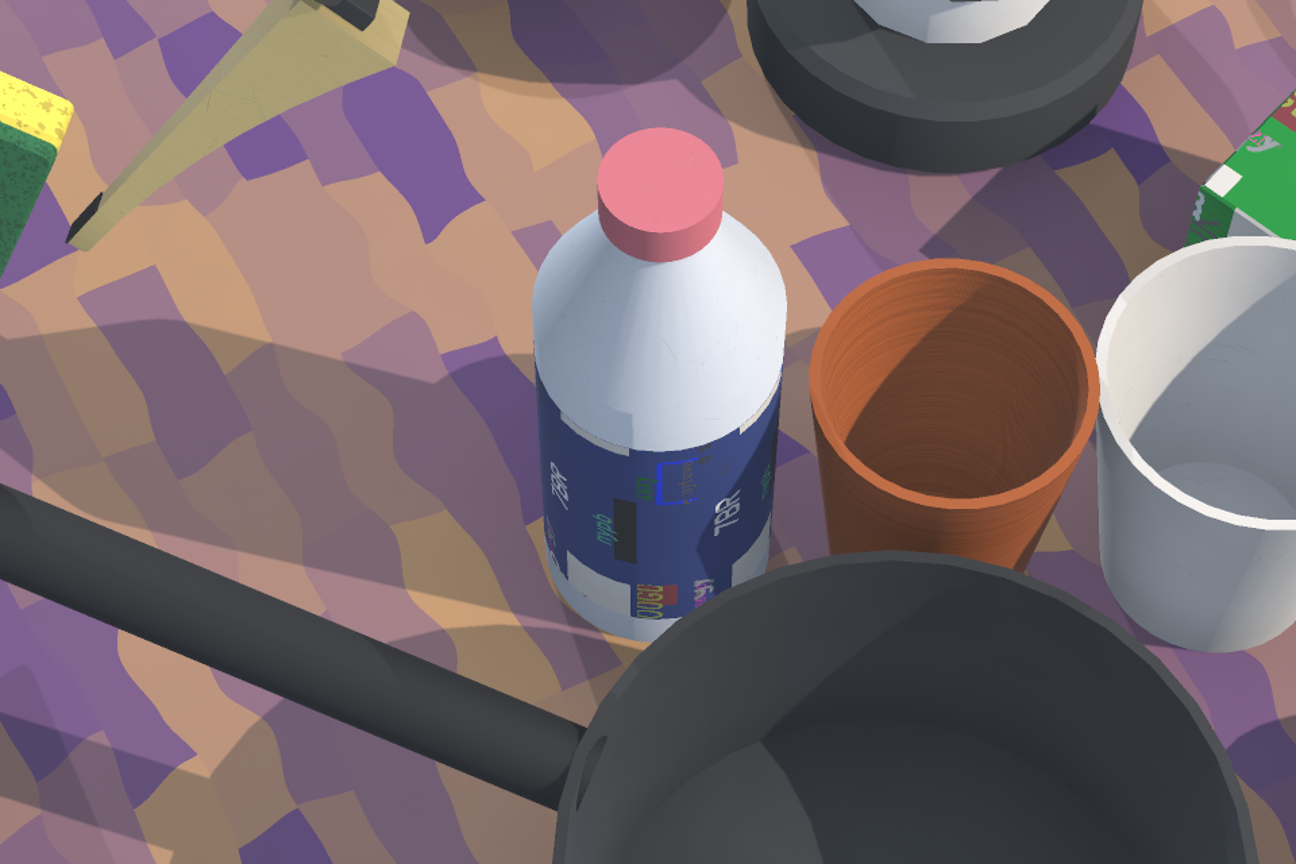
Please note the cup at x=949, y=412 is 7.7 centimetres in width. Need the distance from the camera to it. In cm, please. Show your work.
Actual size = 7.7 cm (given)
Edges: (810, 398), (1092, 426)
Size in pixels = sqrt((1092 - 810)**2 + (426 - 398)**2) = 283 px
Focal length ~ 3250 px
Depth = focal length * actual size / size in pixels = 3250 * 7.7 / 283 = 88.4 cm
